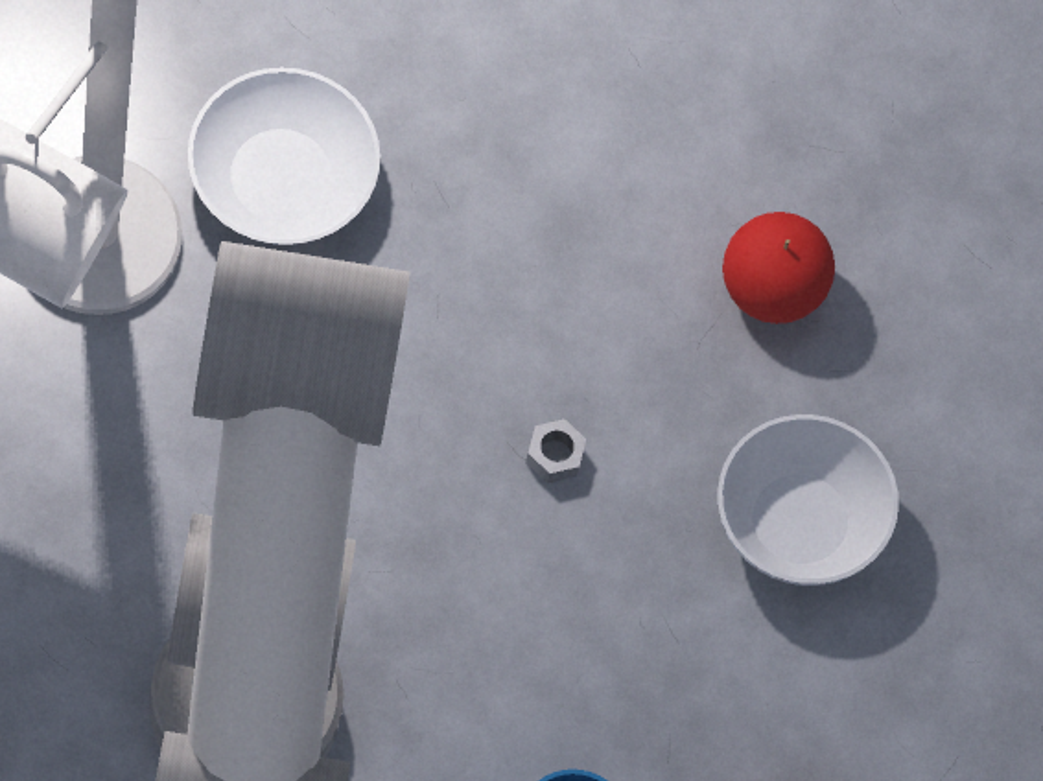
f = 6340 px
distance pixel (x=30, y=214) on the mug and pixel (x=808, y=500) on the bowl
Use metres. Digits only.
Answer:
0.55
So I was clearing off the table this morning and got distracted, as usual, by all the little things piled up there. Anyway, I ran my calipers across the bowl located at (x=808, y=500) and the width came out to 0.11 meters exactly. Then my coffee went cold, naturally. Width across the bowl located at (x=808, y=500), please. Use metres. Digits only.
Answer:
0.11
